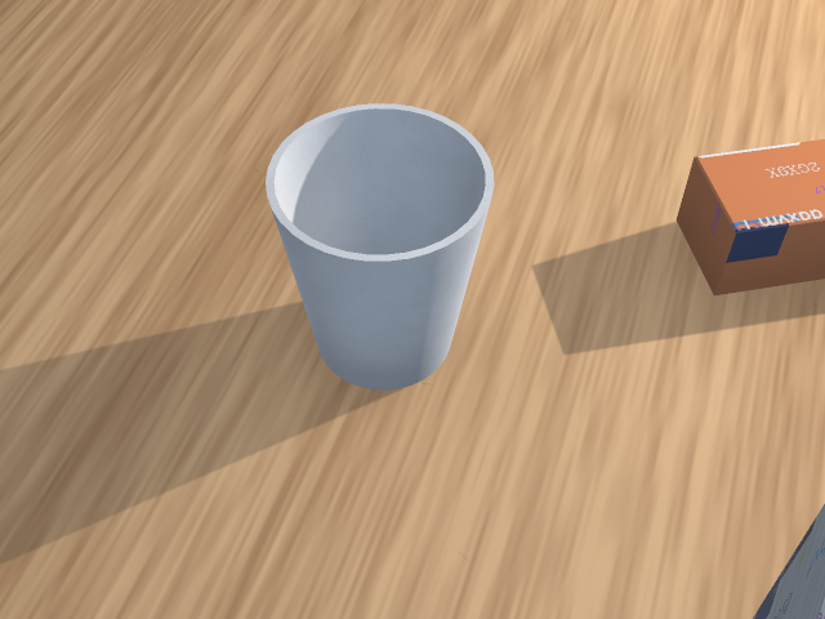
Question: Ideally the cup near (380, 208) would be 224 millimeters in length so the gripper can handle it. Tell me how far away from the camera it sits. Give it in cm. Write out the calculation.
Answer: Real size ≈ 10.8 cm
Endpoints: (354, 106), (440, 364)
Apparent size = √((440 − 354)² + (364 − 106)²) = 272 px
Focal length ≈ 1040 px
Distance from the camera = focal length × real size / apparent size = 1040 × 10.8 / 272 = 41.3 cm
